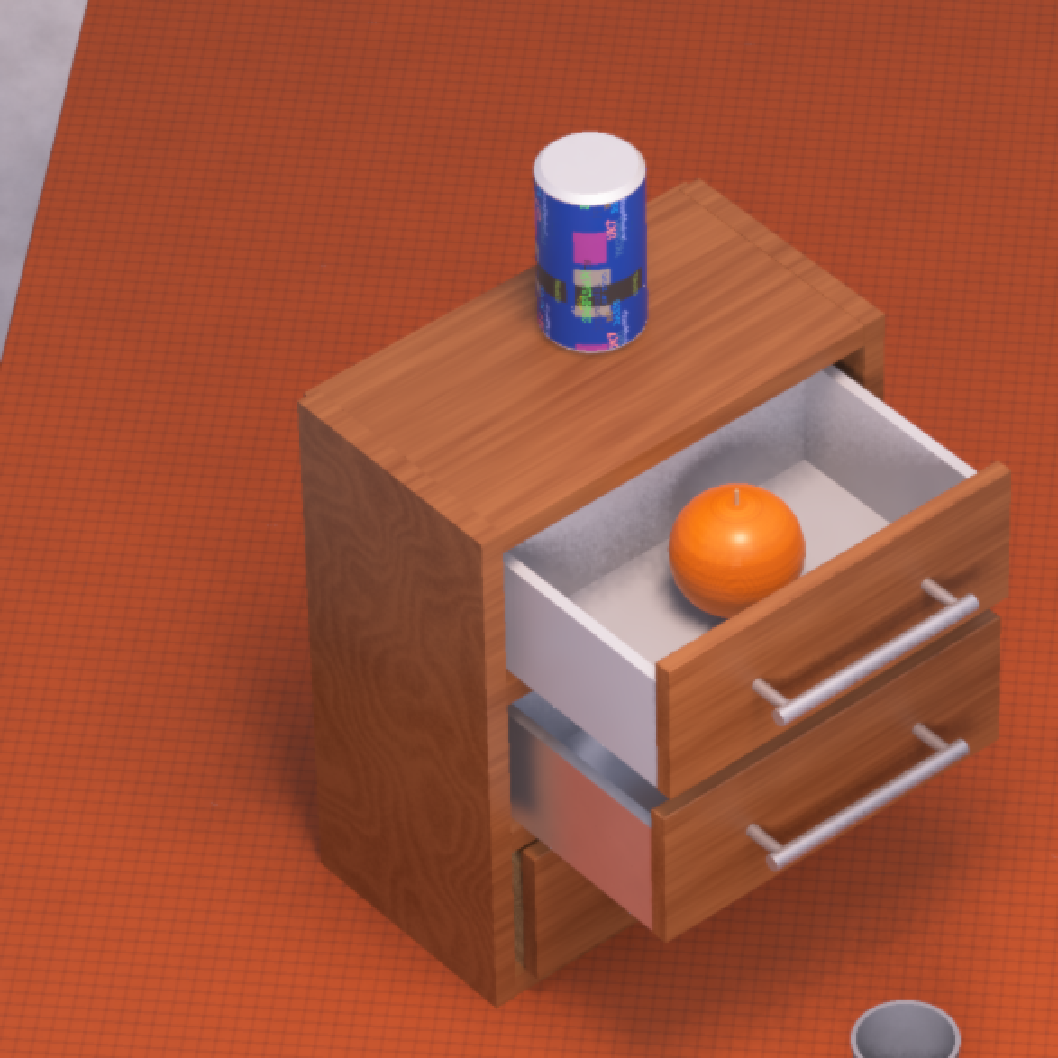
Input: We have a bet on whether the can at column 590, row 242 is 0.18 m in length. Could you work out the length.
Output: 0.13 m
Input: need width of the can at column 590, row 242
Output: 0.06 m
